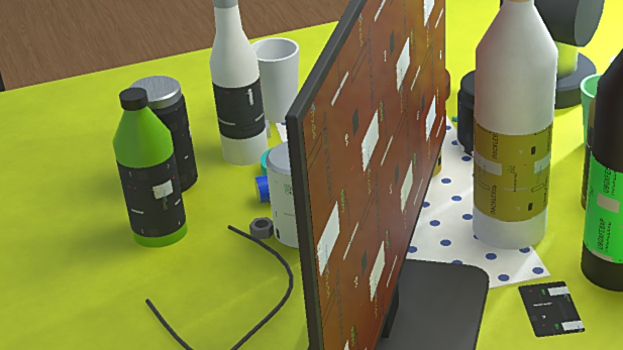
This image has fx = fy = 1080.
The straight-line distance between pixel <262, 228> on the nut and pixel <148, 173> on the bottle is 15 centimeters.
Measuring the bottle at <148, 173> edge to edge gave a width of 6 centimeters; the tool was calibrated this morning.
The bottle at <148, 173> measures 6 centimeters across.
